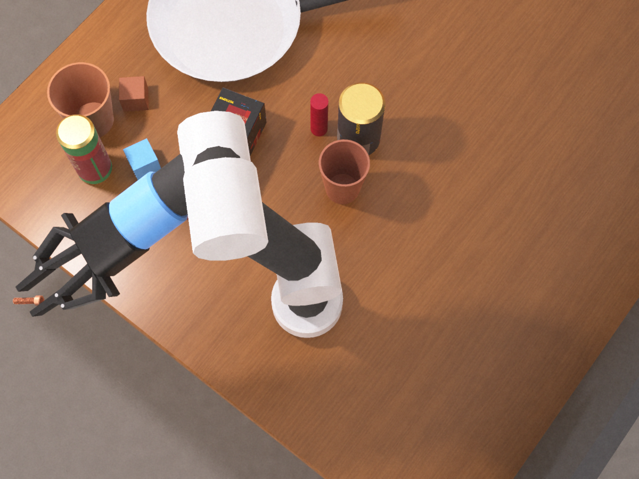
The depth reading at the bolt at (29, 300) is 46 inches.
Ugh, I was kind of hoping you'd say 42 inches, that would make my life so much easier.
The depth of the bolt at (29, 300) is 46 inches.
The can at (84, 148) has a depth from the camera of 53 inches.
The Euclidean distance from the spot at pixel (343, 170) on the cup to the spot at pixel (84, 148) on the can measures 15 inches.
